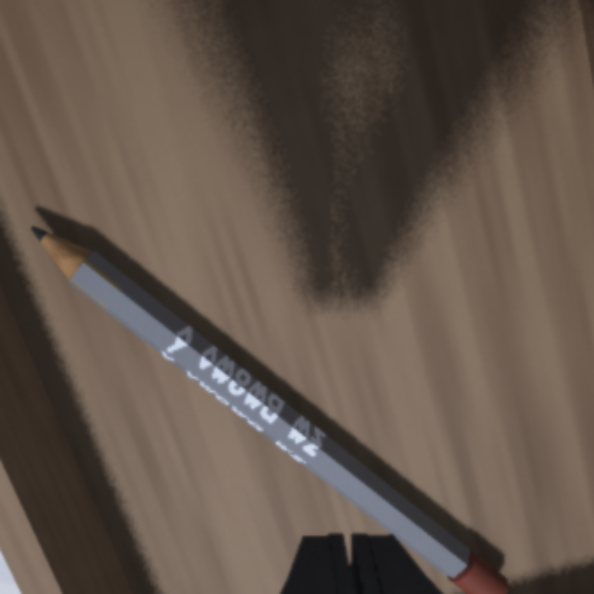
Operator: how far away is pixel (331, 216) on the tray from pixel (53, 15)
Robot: 5.3 centimetres
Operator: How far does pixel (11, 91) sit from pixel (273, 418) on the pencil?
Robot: 6.8 centimetres
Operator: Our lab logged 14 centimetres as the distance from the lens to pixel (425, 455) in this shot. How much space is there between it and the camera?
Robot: 14 centimetres
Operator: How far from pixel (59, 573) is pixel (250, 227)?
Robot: 6.4 centimetres
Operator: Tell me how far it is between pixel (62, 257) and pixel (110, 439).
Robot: 3.6 centimetres
